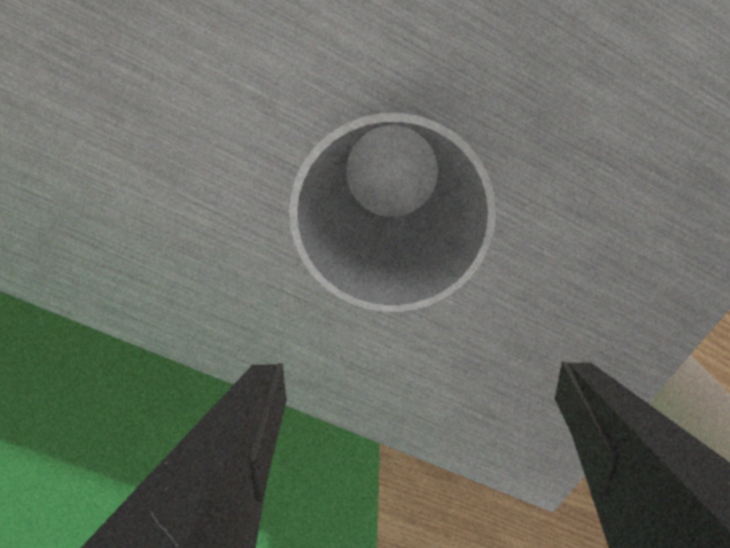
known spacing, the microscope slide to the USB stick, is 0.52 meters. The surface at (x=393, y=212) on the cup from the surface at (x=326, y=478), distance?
roughly 0.591 meters
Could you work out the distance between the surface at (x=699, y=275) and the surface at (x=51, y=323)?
roughly 0.839 meters
